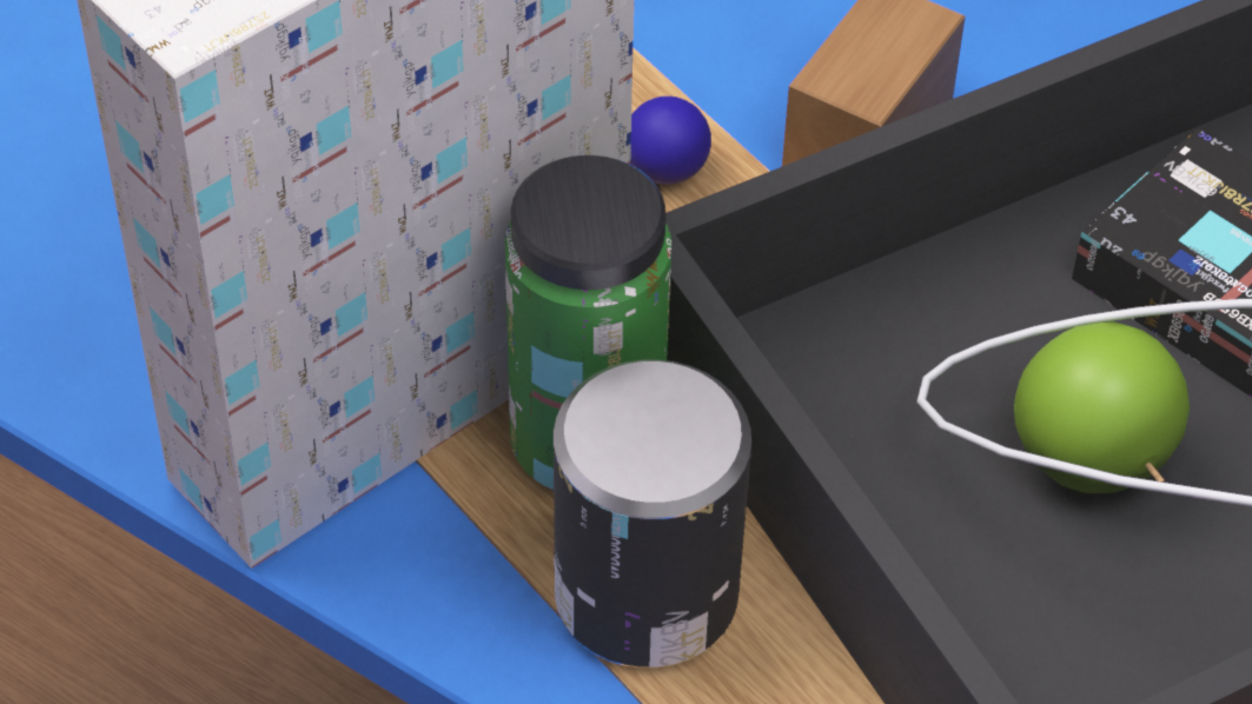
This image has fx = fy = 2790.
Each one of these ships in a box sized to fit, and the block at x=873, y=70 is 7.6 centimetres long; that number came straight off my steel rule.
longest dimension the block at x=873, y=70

That's given as 7.6 centimetres.

